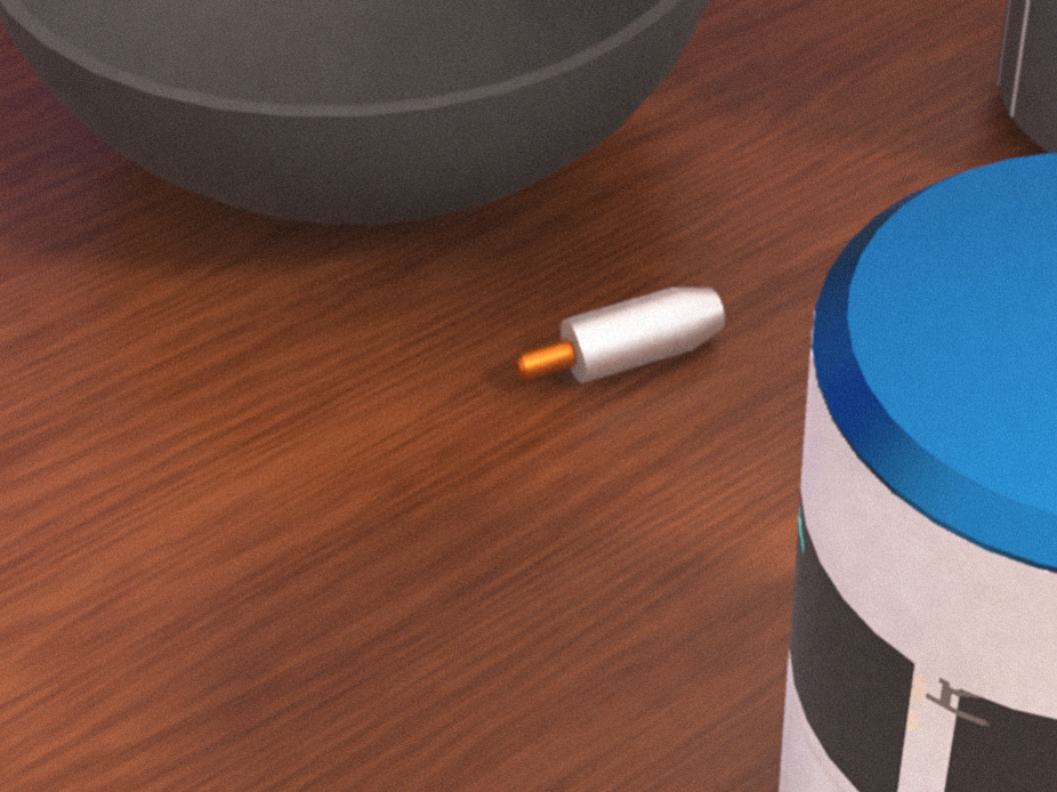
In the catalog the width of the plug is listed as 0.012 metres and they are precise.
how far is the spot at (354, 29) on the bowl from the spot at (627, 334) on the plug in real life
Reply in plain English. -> I get 0.119 metres.
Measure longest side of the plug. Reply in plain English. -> 0.04 metres.
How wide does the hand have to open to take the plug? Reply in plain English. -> 0.012 metres, going by the figure you gave.
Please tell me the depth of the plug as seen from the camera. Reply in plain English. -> Depth: 0.406 metres.
